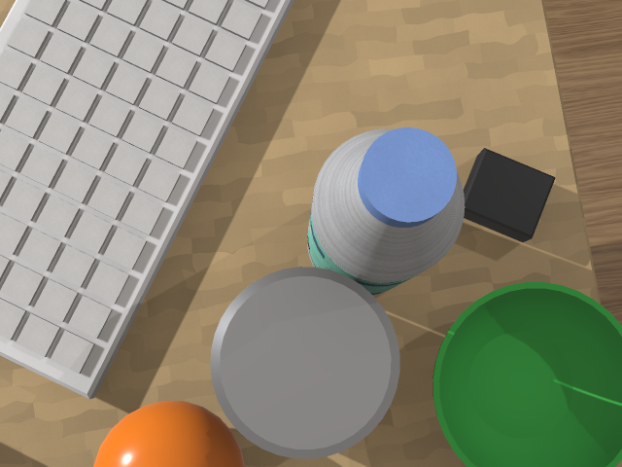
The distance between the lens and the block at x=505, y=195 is 421 millimetres.
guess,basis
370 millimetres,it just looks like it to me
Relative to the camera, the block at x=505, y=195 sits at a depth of 421 millimetres.
